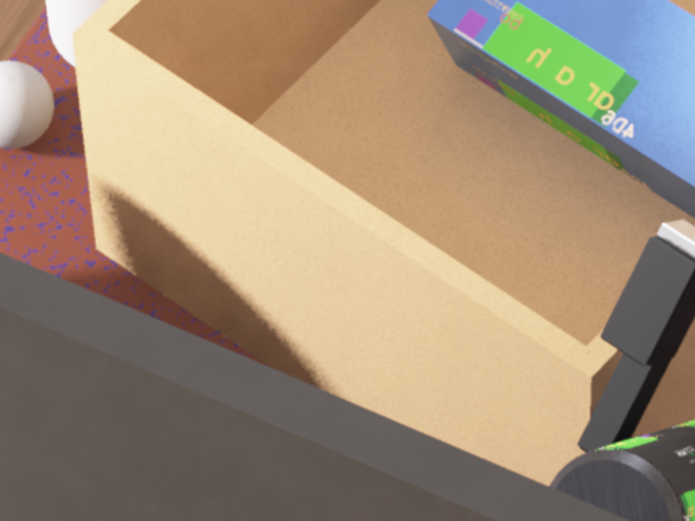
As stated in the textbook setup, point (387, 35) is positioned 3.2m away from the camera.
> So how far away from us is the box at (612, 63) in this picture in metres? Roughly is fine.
3.1m.
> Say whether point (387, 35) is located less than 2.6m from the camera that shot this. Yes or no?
No.
